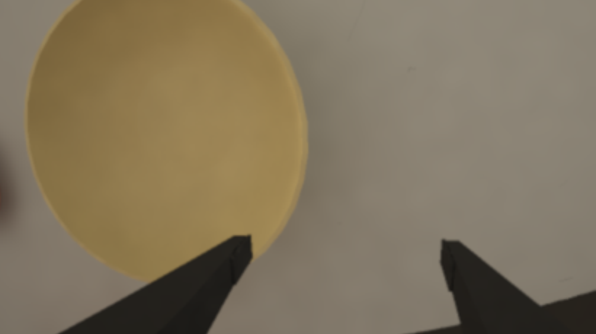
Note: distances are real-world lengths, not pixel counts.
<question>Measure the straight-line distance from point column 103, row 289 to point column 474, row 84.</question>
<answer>33.9cm</answer>
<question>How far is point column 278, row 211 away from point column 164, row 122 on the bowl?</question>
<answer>10.8cm</answer>
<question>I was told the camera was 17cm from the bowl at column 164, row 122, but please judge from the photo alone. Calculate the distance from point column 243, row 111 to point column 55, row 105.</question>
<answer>13.2cm</answer>
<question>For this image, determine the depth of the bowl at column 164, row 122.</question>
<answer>30.7cm</answer>
